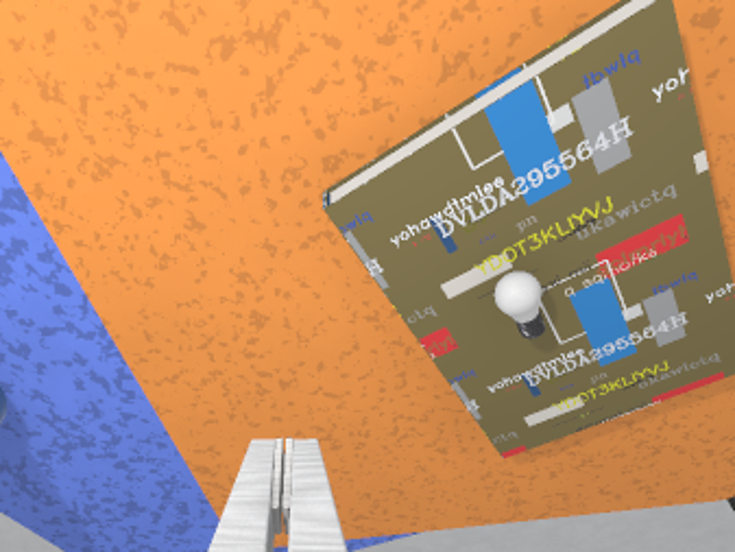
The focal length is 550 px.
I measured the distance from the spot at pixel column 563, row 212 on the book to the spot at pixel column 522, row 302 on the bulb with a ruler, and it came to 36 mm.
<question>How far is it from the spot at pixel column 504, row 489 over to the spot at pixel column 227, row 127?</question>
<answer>approximately 270 mm</answer>
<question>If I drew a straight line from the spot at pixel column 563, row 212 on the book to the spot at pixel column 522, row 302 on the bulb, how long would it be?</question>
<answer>36 mm</answer>
